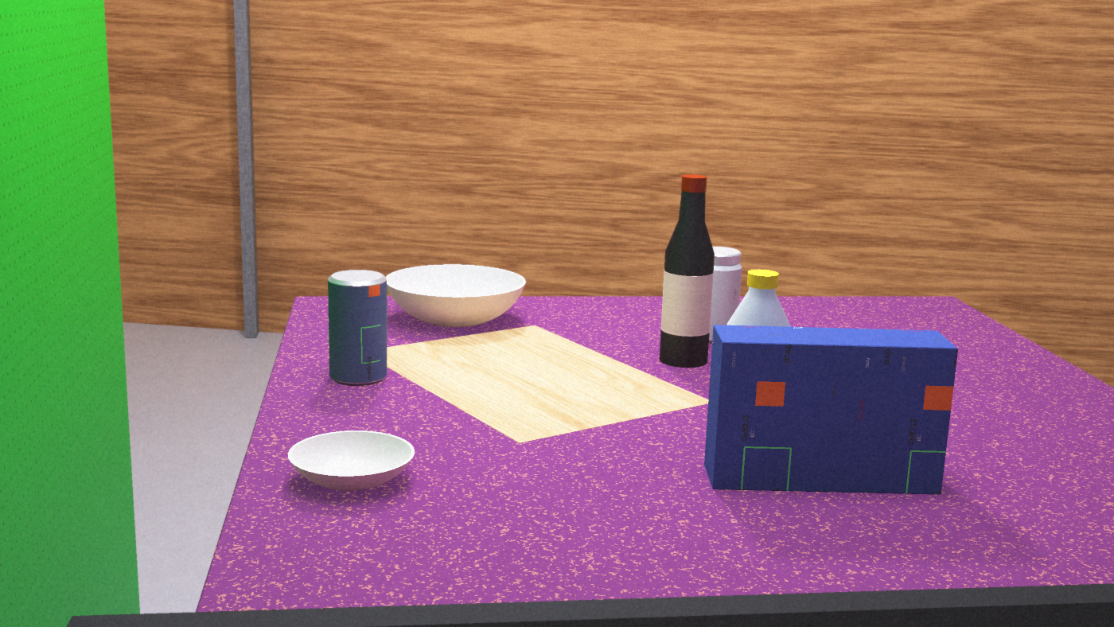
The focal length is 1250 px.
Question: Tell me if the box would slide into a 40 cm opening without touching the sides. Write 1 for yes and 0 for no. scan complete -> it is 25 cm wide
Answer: 1

